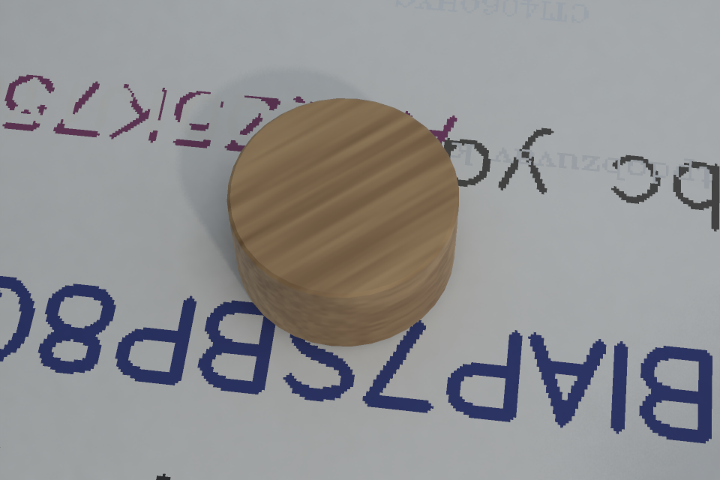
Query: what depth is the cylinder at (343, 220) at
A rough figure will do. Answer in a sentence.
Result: I'd say 35 cm.
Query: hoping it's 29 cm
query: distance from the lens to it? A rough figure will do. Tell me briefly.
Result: 35 cm or so.
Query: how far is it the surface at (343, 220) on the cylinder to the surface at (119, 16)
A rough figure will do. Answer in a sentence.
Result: It's about 11 cm.
